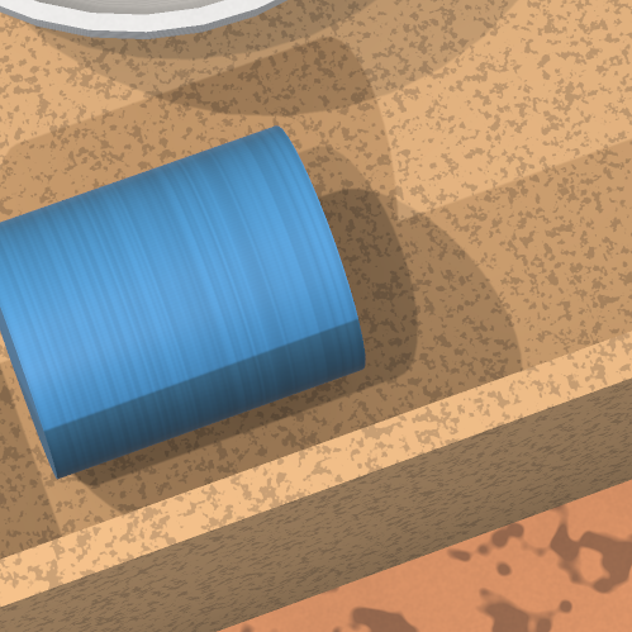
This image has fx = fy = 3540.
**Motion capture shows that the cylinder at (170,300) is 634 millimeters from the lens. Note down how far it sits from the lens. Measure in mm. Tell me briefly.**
Based on your figure, 634 millimeters.

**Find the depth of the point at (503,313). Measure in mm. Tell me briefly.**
684 millimeters from the camera.

